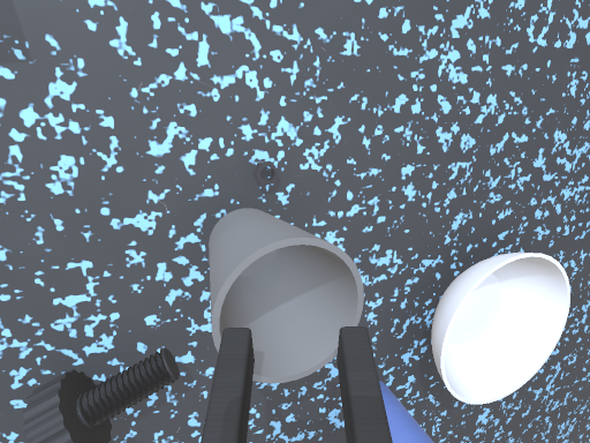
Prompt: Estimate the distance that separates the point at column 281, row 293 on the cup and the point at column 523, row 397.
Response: 34.6 cm

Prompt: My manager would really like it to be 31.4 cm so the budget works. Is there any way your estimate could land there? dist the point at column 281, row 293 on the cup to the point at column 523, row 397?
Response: 34.6 cm

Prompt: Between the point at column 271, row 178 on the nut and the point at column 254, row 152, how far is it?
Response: 1.8 cm

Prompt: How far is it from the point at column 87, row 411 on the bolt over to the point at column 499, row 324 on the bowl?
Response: 32.4 cm

